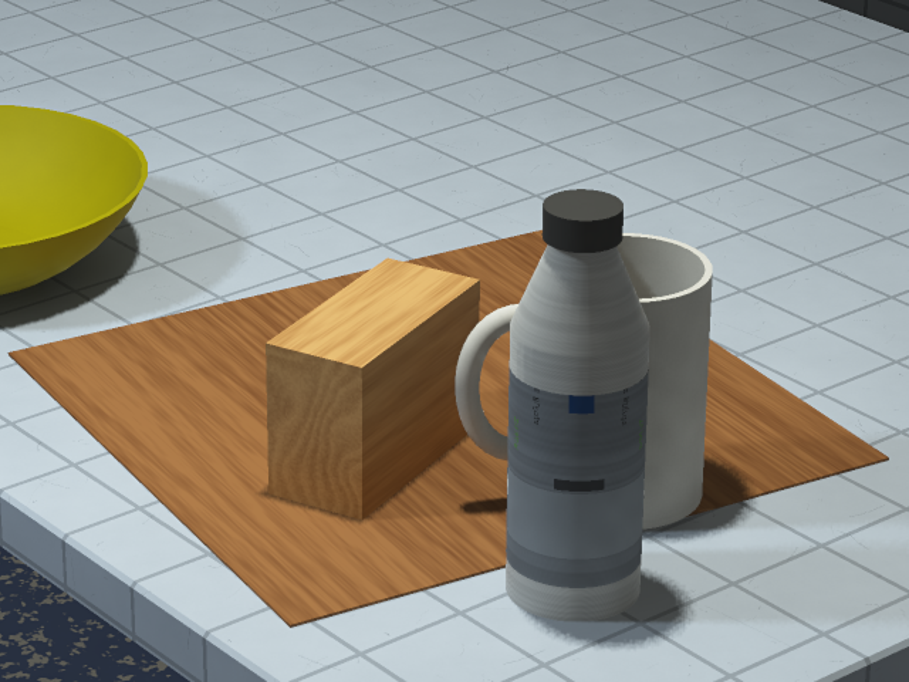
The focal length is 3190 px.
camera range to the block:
1.28 m
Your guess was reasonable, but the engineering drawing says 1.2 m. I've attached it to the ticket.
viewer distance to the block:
1.2 m
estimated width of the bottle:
0.05 m
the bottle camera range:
1.12 m
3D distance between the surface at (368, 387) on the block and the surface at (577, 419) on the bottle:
0.11 m
